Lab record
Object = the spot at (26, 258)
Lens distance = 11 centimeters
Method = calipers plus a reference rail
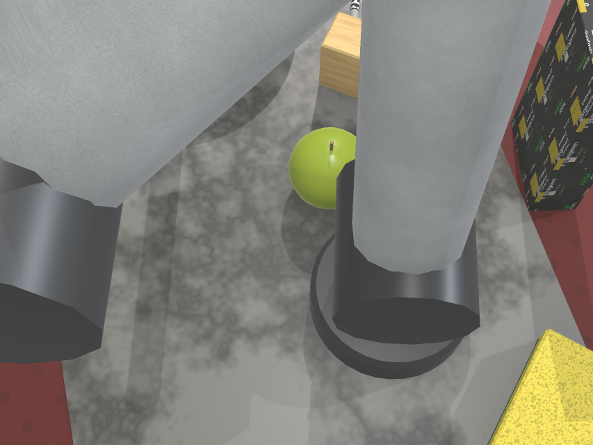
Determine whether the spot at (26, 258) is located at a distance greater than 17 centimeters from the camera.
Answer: no
